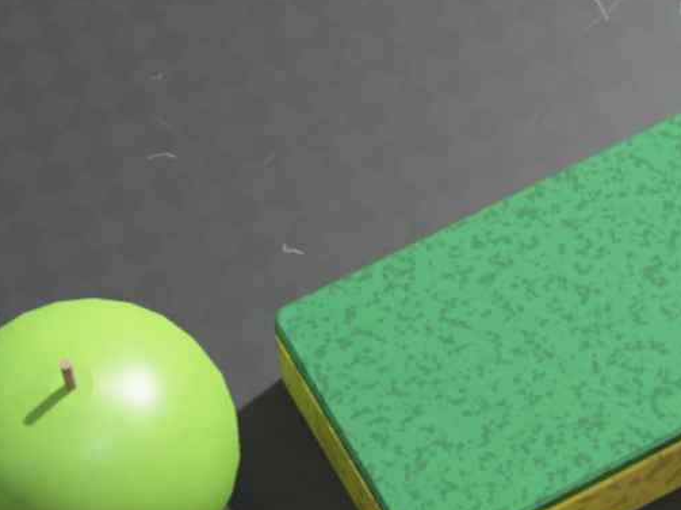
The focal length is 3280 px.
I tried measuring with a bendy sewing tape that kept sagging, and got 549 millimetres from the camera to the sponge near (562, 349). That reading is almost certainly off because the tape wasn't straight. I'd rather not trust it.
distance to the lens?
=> Looks like 731 millimetres.
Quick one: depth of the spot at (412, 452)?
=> Roughly 721 millimetres.
